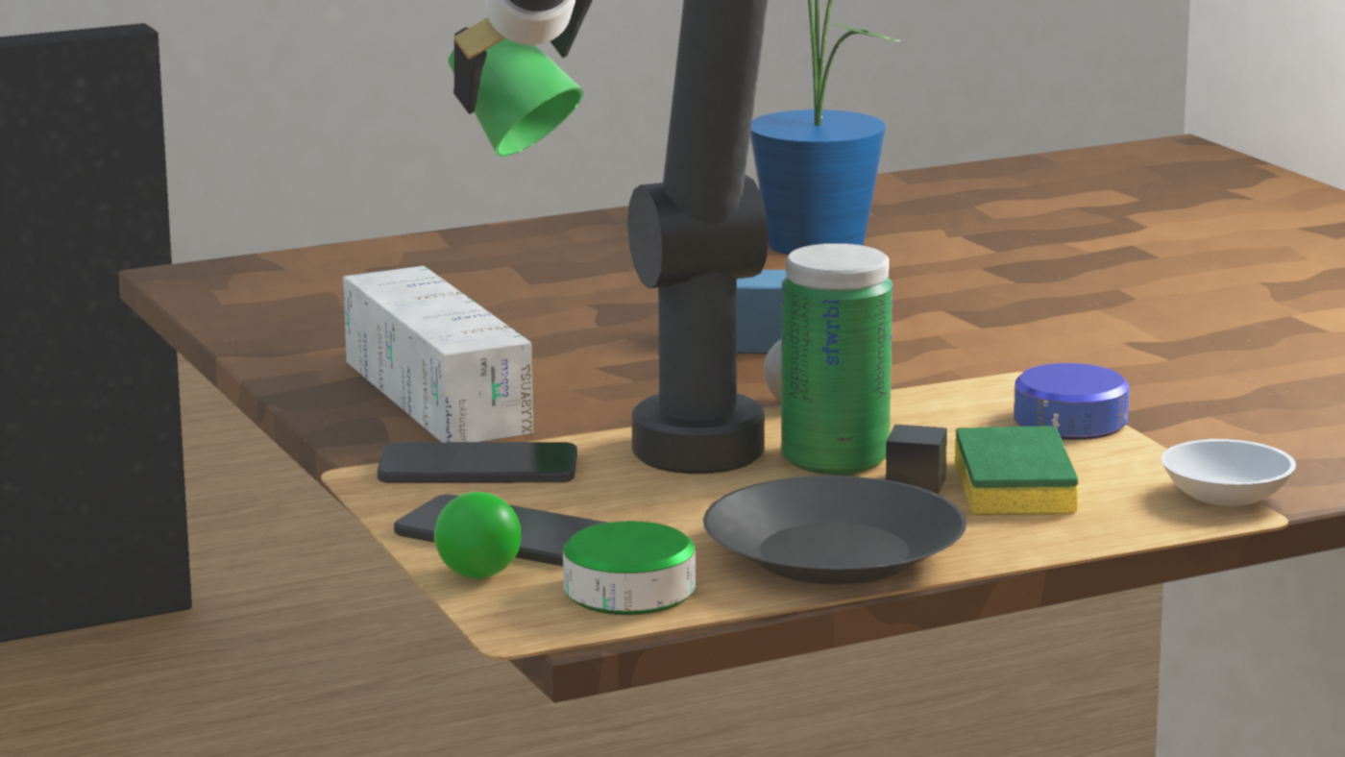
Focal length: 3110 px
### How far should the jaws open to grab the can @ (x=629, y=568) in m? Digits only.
0.08

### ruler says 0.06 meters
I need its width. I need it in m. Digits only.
0.06

